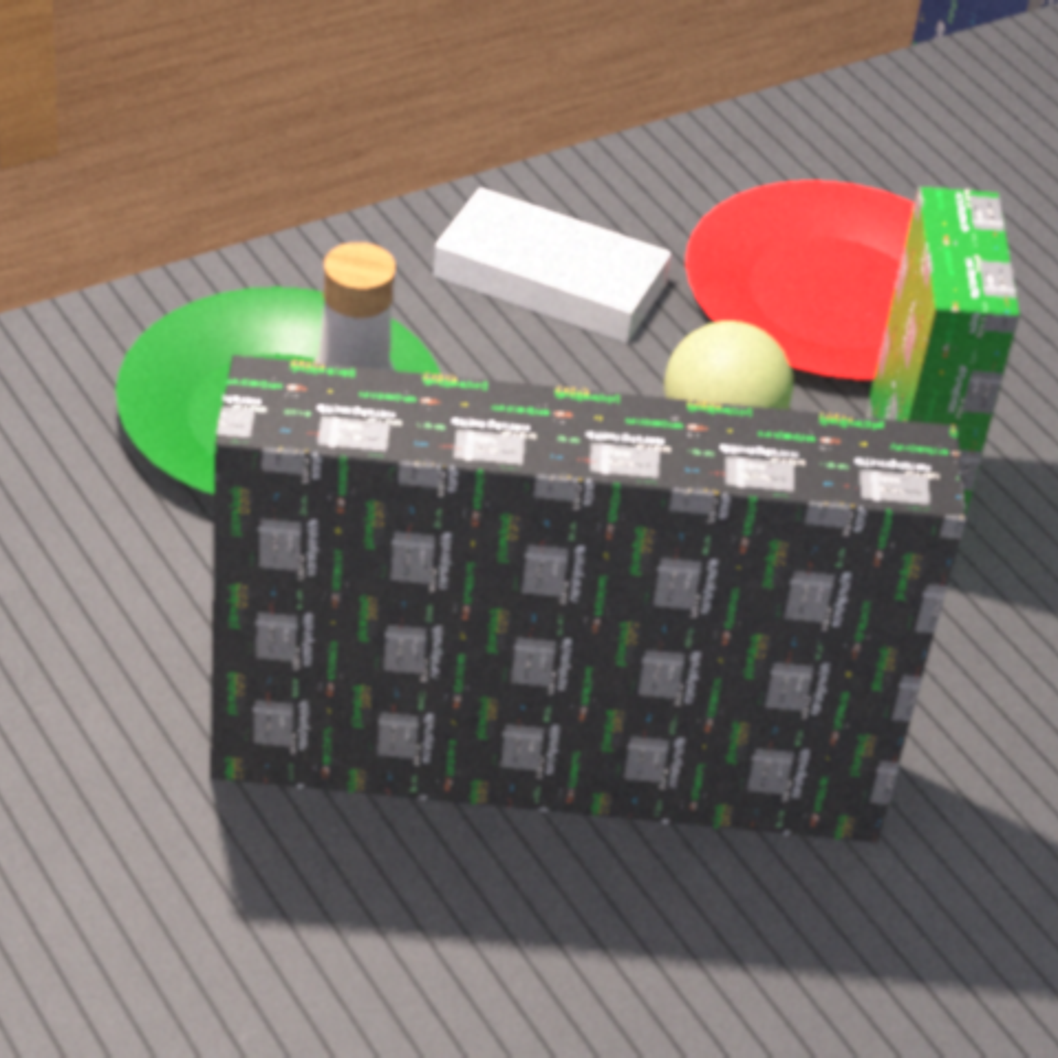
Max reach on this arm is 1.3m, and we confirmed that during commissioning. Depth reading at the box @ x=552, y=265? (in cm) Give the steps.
Real span ~ 12.1 cm
Opposite edges: (449, 230), (653, 299)
Span in pixels = sqrt((653 - 449)**2 + (299 - 230)**2) = 215 px
Focal length ~ 2840 px
Distance = focal length * real span / span in pixels = 2840 * 12.1 / 215 = 159.8 cm
